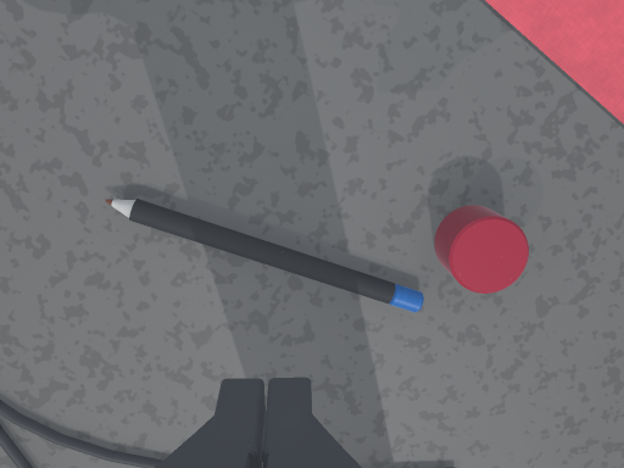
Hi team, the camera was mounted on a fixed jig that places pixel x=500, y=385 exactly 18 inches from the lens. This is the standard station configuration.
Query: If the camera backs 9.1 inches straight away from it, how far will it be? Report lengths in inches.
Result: 27.1 inches
